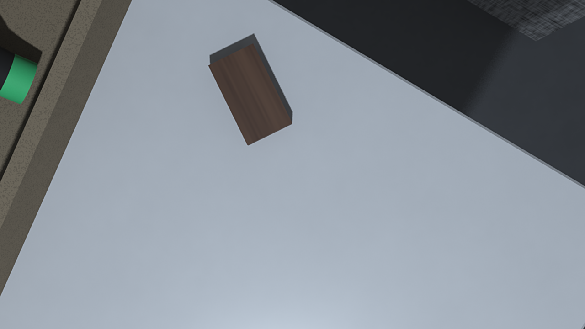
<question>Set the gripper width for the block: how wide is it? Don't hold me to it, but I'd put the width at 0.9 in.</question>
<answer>Around 1.3 in</answer>
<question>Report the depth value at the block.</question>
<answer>Around 25.4 in</answer>
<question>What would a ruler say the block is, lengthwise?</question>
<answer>Around 2.4 in</answer>
